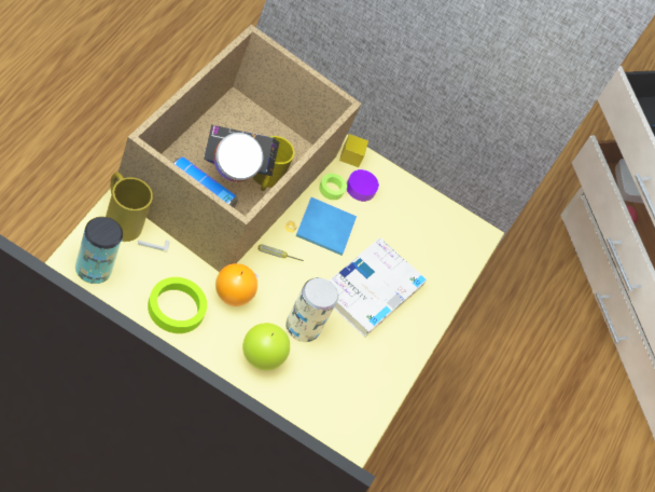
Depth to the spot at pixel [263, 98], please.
2.9 m
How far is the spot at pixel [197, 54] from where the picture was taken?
3.8 m
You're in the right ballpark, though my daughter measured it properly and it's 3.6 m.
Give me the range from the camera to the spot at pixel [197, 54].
3.6 m
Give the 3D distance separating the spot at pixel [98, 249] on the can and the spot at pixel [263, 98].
0.5 m
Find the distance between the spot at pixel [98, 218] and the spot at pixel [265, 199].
0.3 m
